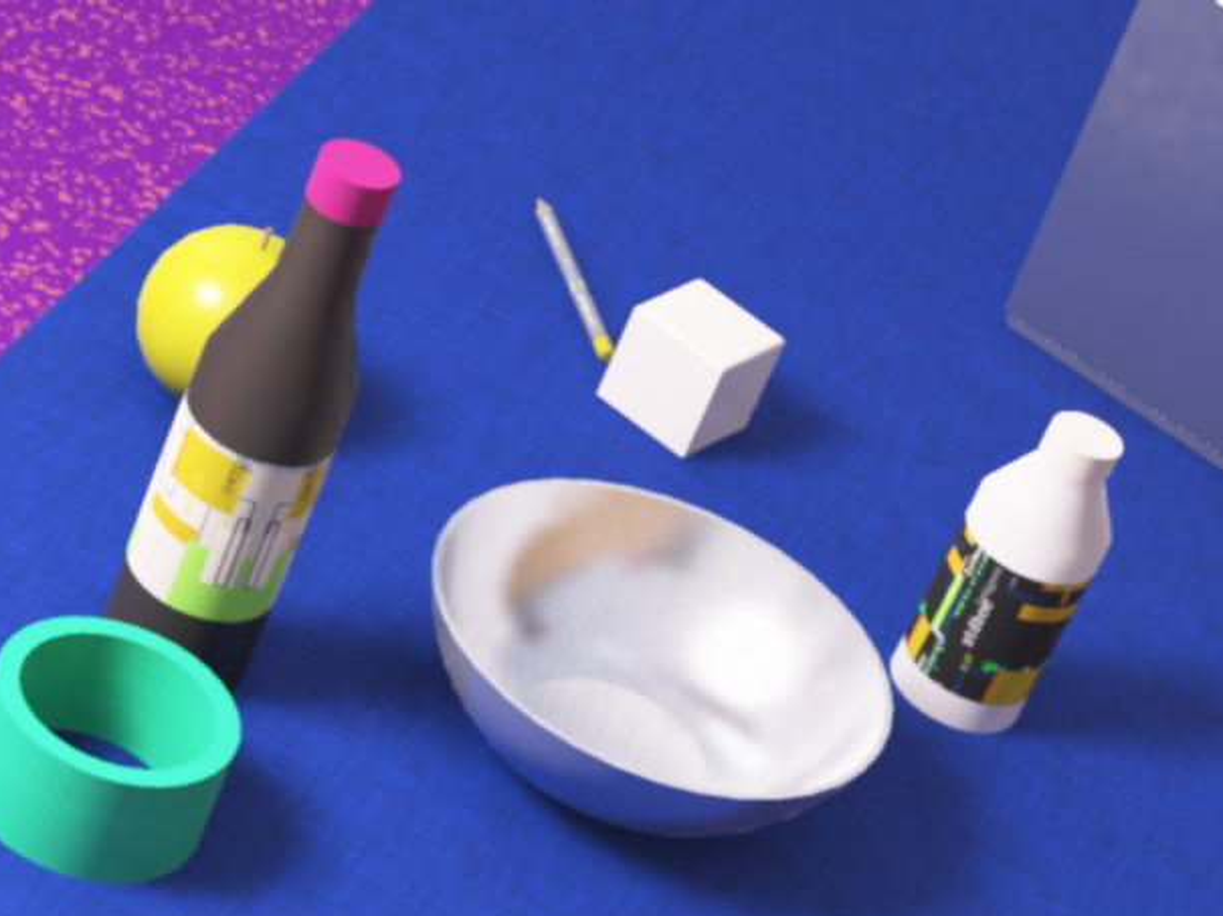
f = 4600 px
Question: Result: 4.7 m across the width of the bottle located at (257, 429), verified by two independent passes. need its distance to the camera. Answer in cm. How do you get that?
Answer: 4.7 m can't be right, so I'll go by the picture.
True span ≈ 5.8 cm
Edge pixels: (193, 376), (339, 435)
Span in the image = sqrt((339 - 193)^2 + (435 - 376)^2) = 157 px
Distance from the camera = focal length * true span / span in the image = 4600 * 5.8 / 157 = 169.9 cm
